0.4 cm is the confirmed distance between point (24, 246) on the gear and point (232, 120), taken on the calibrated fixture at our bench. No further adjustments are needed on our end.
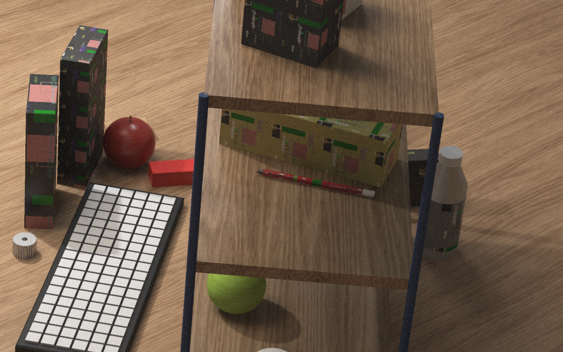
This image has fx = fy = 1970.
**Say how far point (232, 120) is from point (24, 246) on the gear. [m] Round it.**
That 0.4 cm doesn't fit this picture. I'd estimate 0.4 meters.

